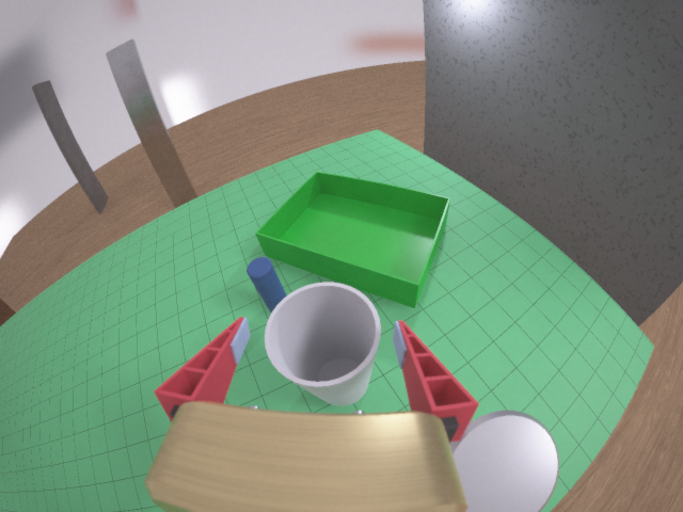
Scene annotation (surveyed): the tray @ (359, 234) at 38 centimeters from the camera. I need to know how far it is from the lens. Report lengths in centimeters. 38 centimeters
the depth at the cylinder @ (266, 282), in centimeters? 26.6 centimeters
